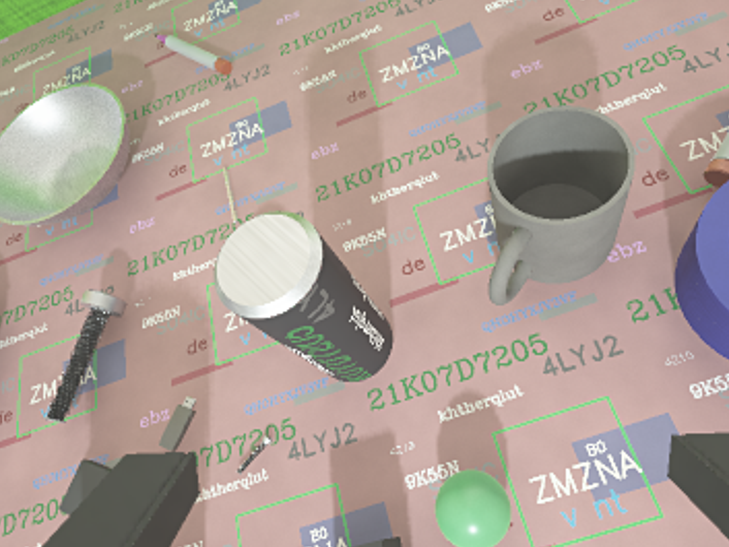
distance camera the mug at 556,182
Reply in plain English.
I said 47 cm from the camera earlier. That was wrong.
The mug at 556,182 sits about 34.9 cm away.
